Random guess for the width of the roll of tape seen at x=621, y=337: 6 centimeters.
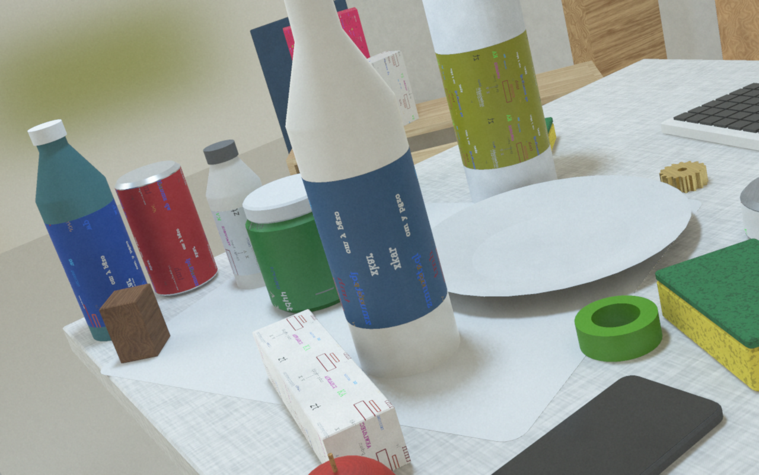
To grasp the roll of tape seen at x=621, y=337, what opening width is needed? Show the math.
Distance from the camera ≈ 59.8 cm
Opposite edges: (578, 336), (659, 321)
Size in the image = √((659 − 578)² + (336 − 321)²) = 82 px
Focal length ≈ 930 px
True size = distance from the camera × size in the image / focal length = 59.8 × 82 / 930 = 5.3 cm
